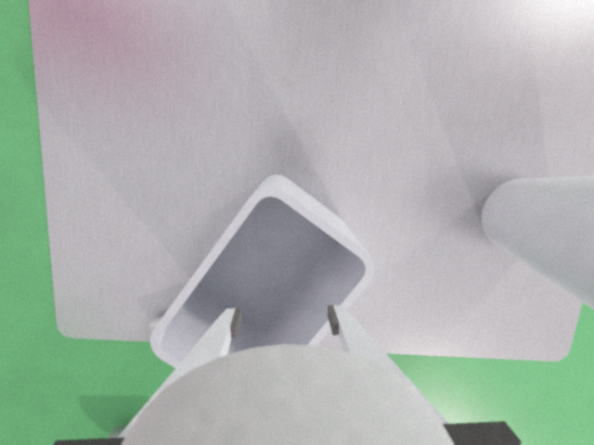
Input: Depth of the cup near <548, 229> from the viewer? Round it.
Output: 19 cm
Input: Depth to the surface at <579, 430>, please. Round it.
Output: 31 cm
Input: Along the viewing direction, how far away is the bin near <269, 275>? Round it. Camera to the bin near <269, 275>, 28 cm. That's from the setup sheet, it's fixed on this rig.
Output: 28 cm
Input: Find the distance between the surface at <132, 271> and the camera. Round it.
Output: 28 cm
